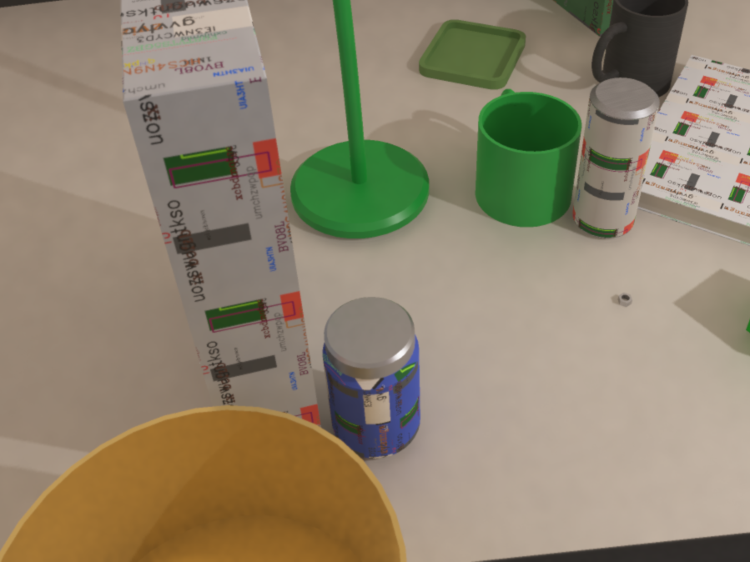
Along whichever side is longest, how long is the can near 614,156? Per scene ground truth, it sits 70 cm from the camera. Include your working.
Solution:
Distance from the camera ≈ 70.0 cm (given)
Opposite edges: (597, 236), (628, 78)
Apparent size = √((628 - 597)² + (236 - 78)²) = 161 px
Focal length ≈ 860 px
True size = distance from the camera · apparent size / focal length = 70.0 · 161 / 860 = 13.1 cm
